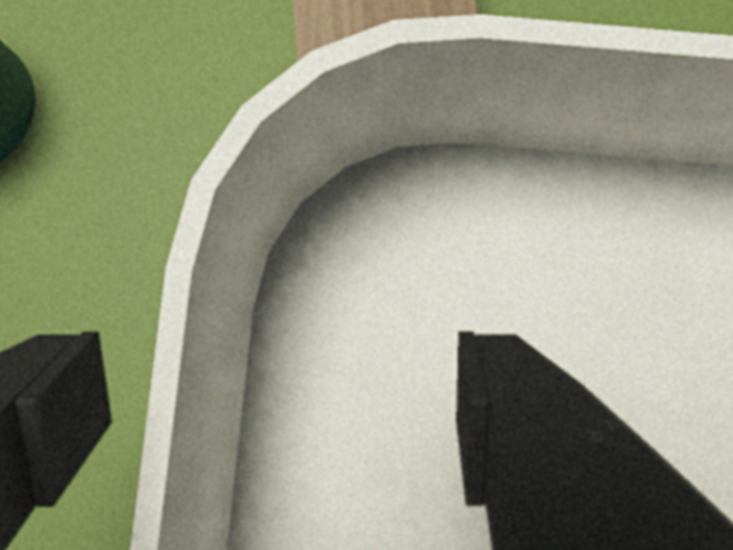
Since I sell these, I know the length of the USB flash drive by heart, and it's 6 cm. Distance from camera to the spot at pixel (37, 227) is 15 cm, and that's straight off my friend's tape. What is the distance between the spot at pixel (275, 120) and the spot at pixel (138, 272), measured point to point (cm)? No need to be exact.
Roughly 6 cm
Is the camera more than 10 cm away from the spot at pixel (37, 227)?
Yes
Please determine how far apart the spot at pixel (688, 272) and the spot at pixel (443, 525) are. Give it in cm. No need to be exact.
Roughly 6 cm
